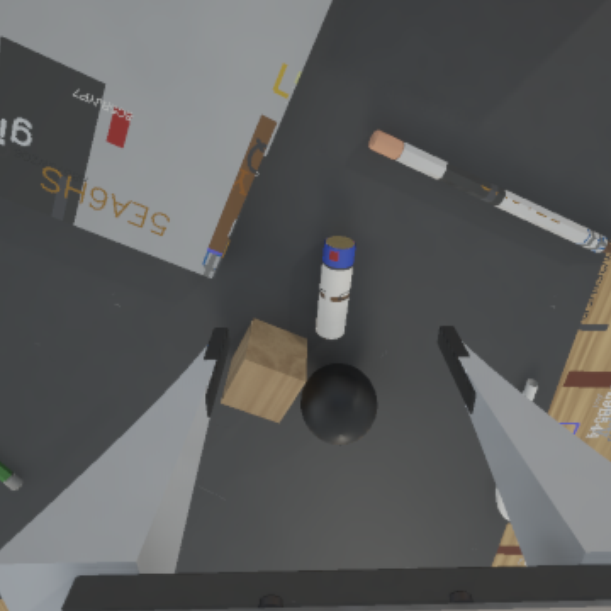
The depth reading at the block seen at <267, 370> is 20 cm.
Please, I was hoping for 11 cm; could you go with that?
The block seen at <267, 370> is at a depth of 20 cm.
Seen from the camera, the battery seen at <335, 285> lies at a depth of 19 cm.
